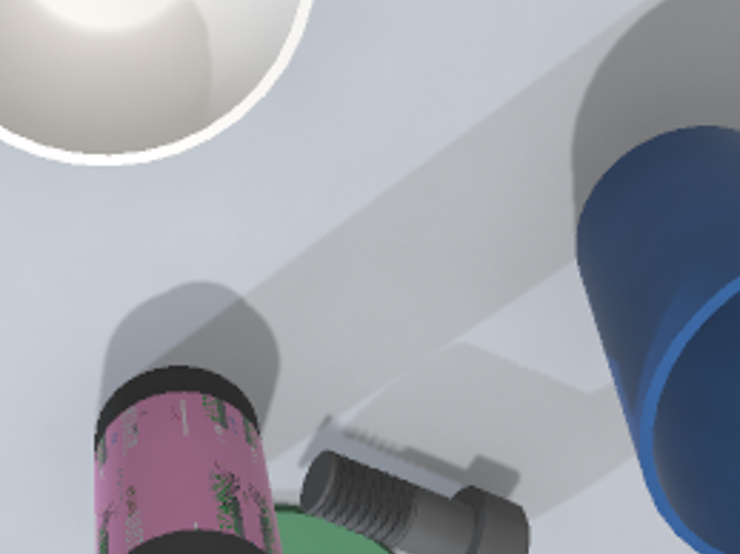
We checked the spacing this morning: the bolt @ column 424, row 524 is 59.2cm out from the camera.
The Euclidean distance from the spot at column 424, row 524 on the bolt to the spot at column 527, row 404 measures 6.2cm.
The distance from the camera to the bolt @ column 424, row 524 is 59.2cm.
